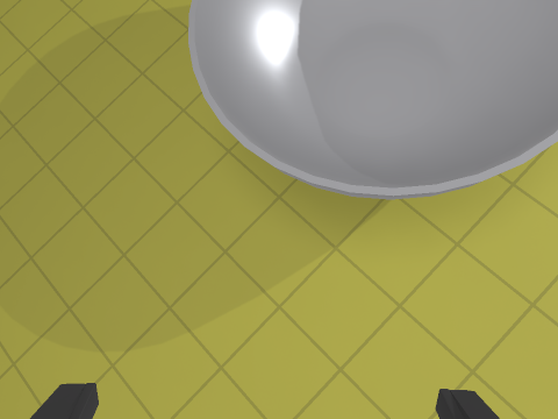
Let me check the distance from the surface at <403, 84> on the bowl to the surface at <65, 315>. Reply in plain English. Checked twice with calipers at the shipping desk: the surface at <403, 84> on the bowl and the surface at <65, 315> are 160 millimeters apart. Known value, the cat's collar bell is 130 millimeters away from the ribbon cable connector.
Straight-line distance, the surface at <403, 84> on the bowl to the surface at <65, 315>: 160 millimeters.
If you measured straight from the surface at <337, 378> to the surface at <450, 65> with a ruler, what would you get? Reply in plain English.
The surface at <337, 378> and the surface at <450, 65> are 124 millimeters apart.
